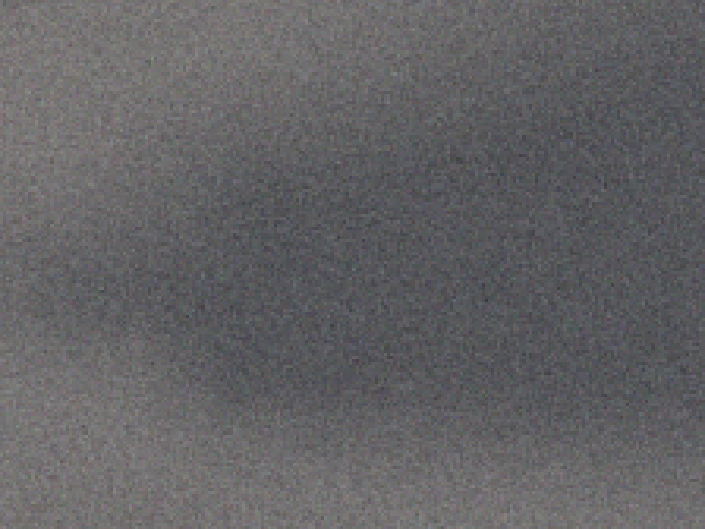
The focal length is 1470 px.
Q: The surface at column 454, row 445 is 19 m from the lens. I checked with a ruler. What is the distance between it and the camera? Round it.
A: It looks closer to 19 cm, so I'd double-check that 19 m.
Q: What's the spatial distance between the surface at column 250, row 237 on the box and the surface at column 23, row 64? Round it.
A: 3 cm.
